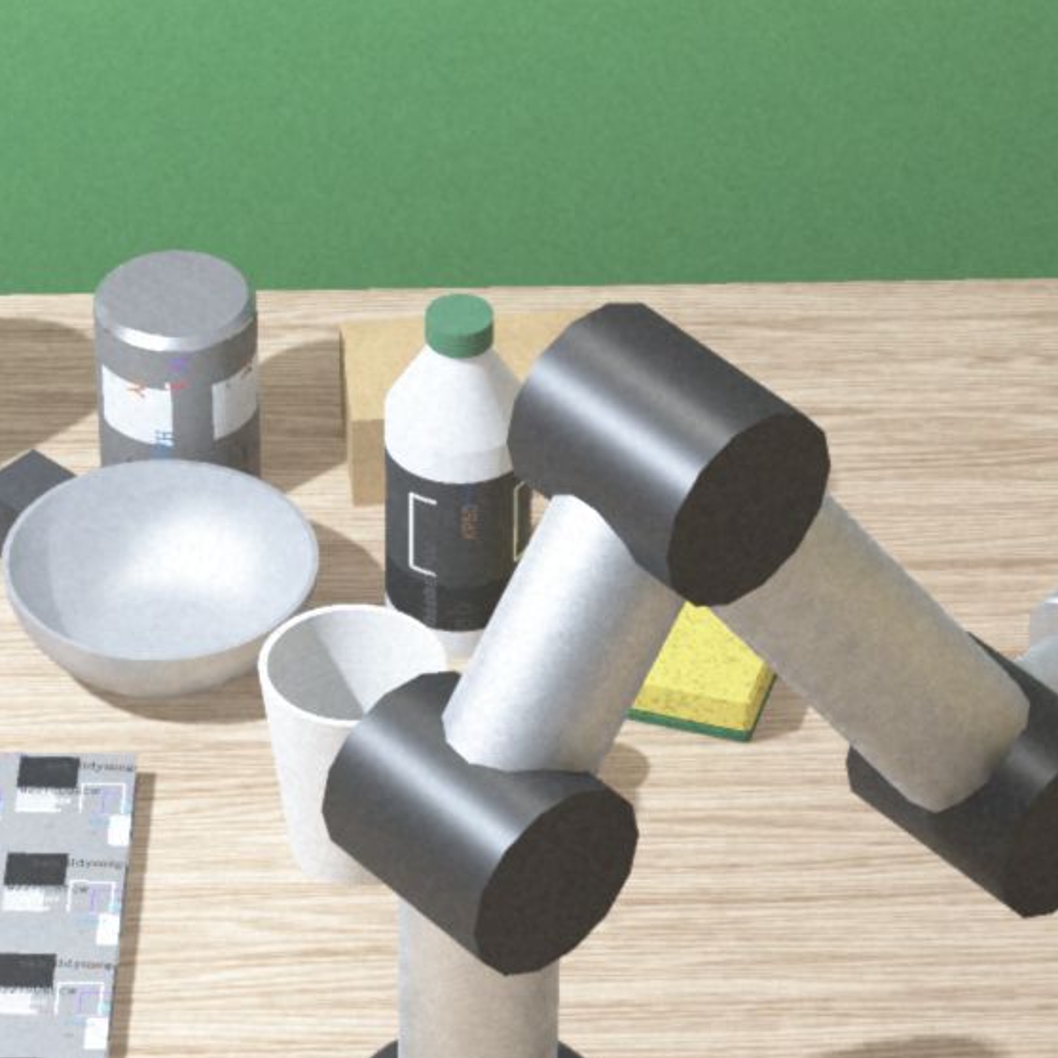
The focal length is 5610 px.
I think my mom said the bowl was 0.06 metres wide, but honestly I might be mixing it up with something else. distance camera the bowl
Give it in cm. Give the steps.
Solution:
True span ≈ 13.8 cm
Opposite edges: (4, 579), (315, 579)
Apparent span = 315 − 4 = 311 px
Depth = focal length × true span / apparent span = 5610 × 13.8 / 311 = 248.9 cm
